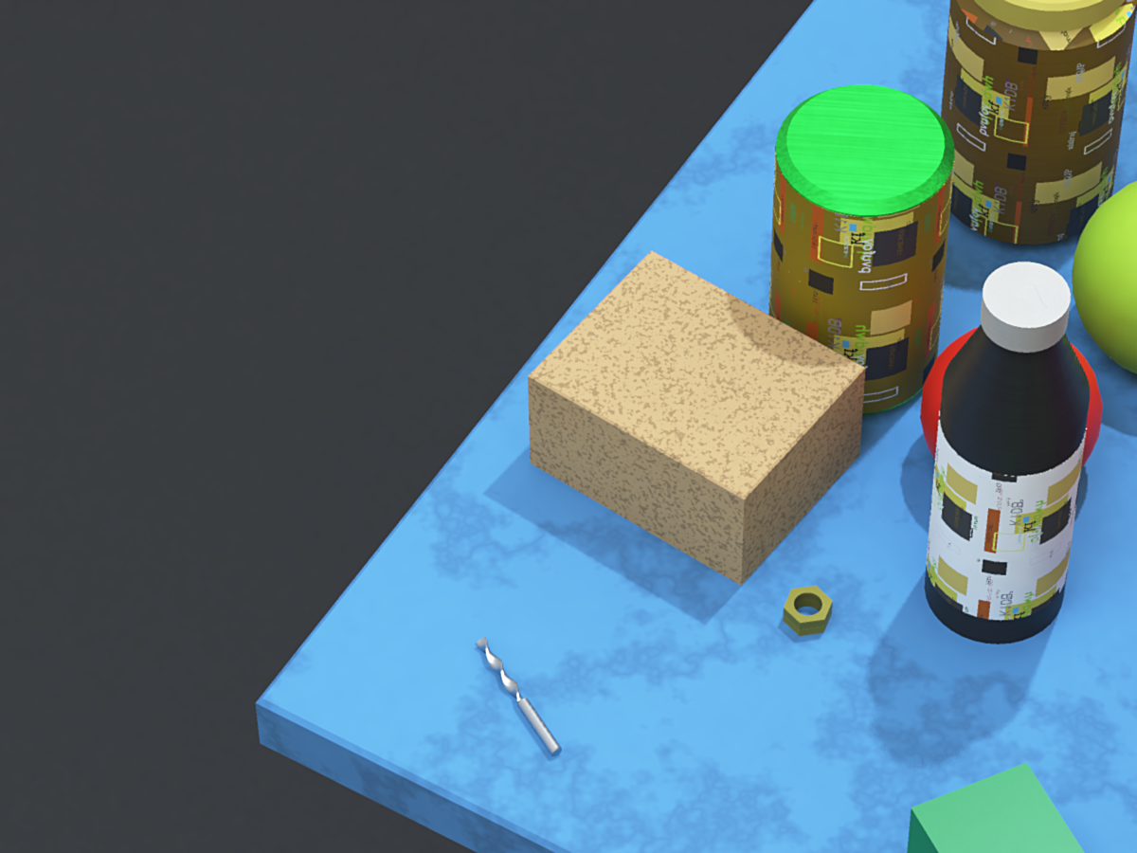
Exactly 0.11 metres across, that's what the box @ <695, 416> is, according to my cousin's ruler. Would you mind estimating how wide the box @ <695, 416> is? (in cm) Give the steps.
Physical size ≈ 11.0 cm (given)
Answer: 11.0 cm
